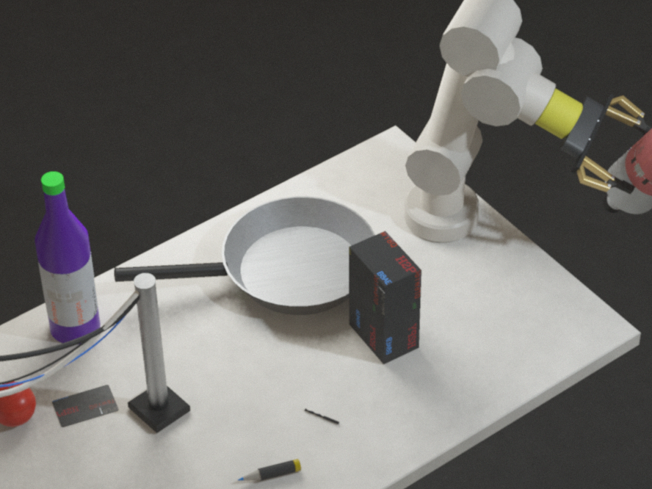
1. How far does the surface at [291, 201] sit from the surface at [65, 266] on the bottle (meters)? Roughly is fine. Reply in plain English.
As the crow flies, the surface at [65, 266] on the bottle to the surface at [291, 201] is 0.4 m.
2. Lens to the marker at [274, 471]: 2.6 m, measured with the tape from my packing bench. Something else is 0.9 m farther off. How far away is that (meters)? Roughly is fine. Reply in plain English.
Going by the figure you gave, it's 3.5 m.
